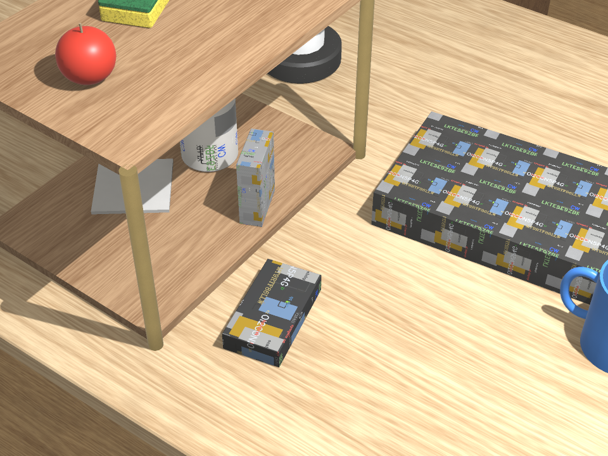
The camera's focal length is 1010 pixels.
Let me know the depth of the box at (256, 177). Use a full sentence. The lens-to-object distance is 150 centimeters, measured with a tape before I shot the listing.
The depth of the box at (256, 177) is 150 centimeters.
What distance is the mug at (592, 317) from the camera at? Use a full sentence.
Measured from the camera, the mug at (592, 317) is 137.1 centimeters away.
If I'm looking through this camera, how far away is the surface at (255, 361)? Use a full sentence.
The camera is separated from the surface at (255, 361) by 140.6 centimeters.
